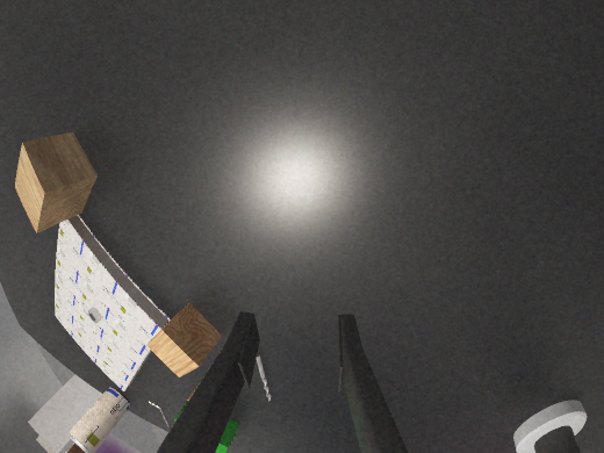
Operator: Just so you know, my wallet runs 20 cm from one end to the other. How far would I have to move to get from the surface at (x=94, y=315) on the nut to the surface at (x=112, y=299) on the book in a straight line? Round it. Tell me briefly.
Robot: Roughly 5 cm in a straight line.
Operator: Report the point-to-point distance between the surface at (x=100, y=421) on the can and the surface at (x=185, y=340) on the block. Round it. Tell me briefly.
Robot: Straight line: 35 cm.
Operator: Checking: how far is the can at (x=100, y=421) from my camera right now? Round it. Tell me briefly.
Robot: 32 cm.
